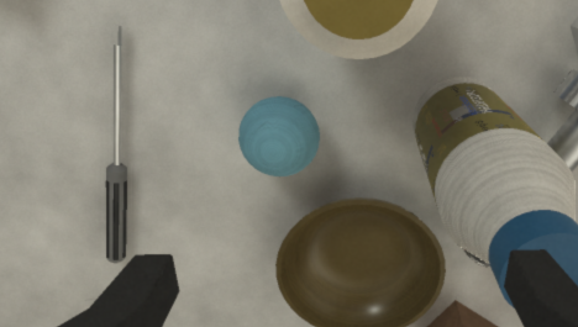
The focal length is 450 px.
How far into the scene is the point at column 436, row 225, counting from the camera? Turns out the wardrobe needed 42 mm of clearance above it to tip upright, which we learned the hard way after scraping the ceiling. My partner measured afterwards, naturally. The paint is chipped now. around 278 mm
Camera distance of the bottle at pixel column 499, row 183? around 141 mm
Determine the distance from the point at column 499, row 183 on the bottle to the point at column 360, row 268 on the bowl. around 167 mm
